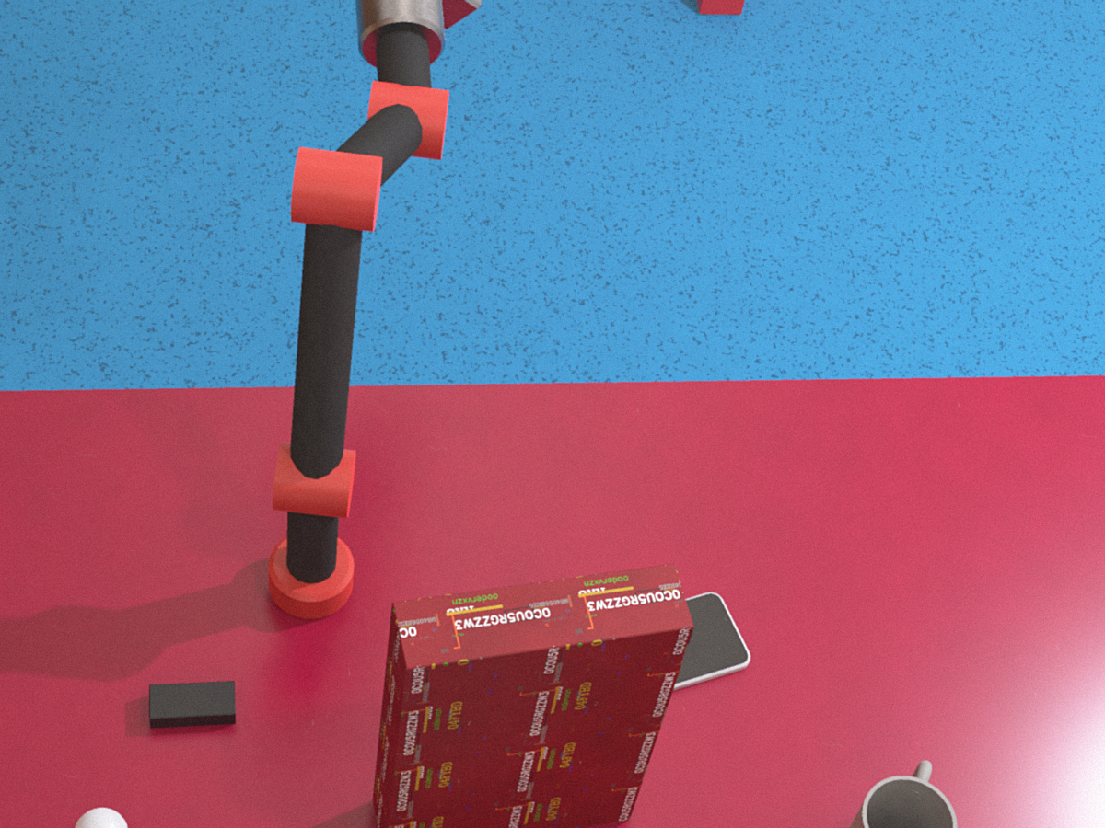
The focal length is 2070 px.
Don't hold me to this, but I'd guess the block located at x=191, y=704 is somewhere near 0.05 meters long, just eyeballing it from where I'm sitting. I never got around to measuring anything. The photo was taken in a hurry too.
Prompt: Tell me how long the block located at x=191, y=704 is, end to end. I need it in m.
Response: 0.07 meters

